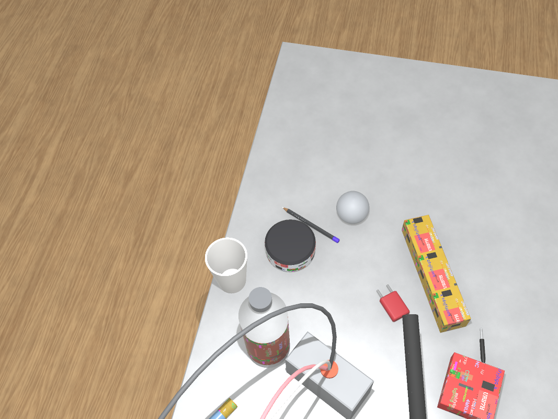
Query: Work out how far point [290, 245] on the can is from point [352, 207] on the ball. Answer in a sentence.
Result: My estimate is 12.2 centimeters.
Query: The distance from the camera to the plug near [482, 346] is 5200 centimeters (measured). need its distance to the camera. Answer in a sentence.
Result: About 95.7 centimeters, going by the photo. Is 5200 centimeters a typo?
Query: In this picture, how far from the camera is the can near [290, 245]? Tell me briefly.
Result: Depth: 102.6 centimeters.
